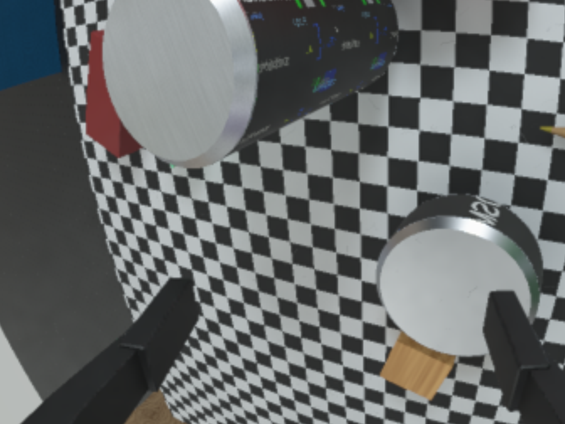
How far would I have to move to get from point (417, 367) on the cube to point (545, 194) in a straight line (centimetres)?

12 centimeters

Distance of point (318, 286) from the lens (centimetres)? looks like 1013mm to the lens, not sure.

30.1 centimeters

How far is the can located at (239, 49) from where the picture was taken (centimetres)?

11.1 centimeters

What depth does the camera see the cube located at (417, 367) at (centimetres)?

24 centimeters

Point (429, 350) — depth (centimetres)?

23.5 centimeters

